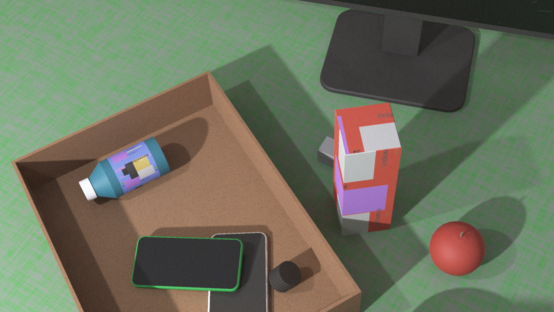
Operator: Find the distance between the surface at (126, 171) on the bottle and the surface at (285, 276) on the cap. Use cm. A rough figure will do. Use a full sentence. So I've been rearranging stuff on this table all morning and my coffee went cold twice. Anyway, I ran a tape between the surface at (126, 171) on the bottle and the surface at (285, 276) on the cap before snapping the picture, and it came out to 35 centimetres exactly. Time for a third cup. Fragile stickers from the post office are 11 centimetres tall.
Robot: A string stretched from the surface at (126, 171) on the bottle to the surface at (285, 276) on the cap would measure 35 centimetres.
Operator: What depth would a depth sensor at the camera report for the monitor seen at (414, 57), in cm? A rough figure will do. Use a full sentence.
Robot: The monitor seen at (414, 57) has a depth from the camera of 160 centimetres.
